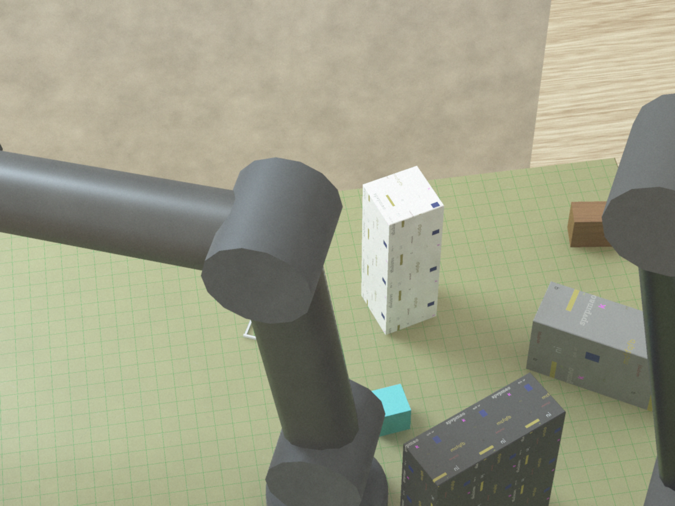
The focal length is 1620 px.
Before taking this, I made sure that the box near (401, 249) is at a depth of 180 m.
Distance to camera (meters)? I think there's been a mix-up: it looks like 1.78 m, not 180 m.
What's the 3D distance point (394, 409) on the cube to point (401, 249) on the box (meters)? 0.18 m.
